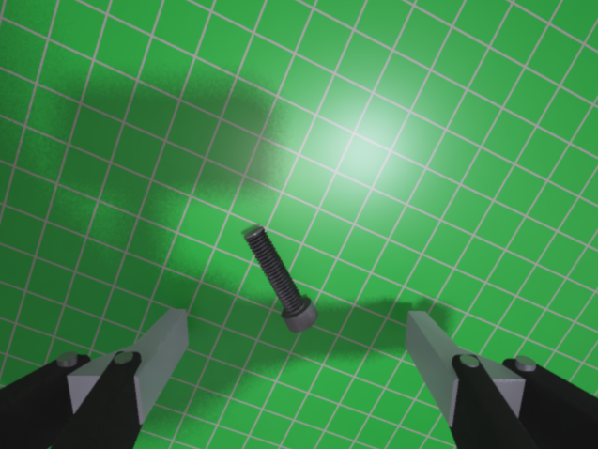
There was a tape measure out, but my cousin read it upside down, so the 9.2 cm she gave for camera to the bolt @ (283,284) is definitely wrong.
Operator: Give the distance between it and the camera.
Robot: That's 11.3 cm.
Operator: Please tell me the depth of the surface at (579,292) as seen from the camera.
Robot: It's roughly 12.9 cm from the lens.
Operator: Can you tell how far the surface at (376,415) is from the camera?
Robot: I'd estimate 13.8 cm.
